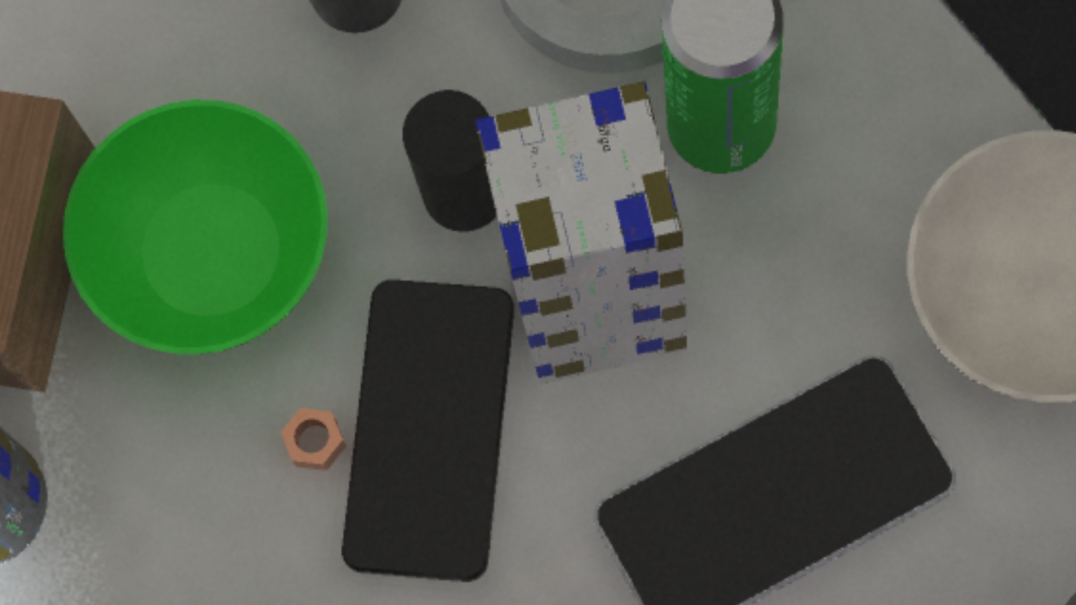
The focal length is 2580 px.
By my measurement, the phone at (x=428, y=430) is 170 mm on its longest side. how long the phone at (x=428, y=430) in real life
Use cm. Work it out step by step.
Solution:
Real size = 17.0 cm (given)
Answer: 17.0 cm
